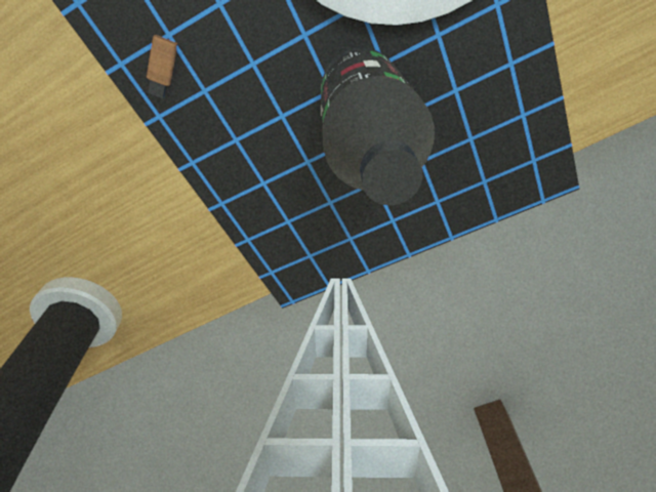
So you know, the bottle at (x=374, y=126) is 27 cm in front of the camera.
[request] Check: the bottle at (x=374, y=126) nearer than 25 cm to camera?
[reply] No
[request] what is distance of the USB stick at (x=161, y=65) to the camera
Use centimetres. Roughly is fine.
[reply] 41
